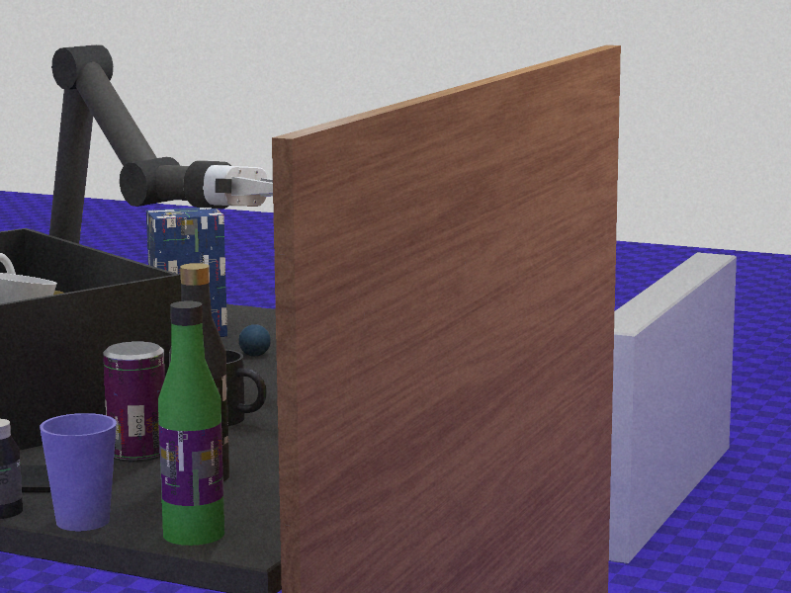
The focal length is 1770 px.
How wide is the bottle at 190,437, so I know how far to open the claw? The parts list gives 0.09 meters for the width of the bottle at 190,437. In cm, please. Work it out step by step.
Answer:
Real size: about 9.0 cm (as stated)
Answer: 9.0 cm
